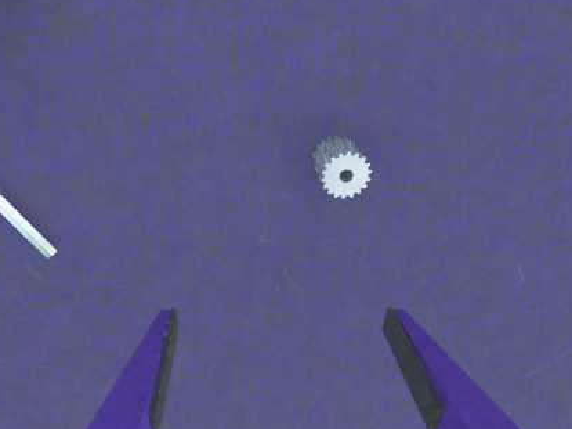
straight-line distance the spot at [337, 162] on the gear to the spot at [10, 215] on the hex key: 0.153 metres
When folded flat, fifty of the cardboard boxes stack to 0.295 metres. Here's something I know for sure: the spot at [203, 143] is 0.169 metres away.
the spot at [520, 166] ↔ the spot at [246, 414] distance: 0.225 metres
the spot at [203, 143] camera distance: 0.169 metres
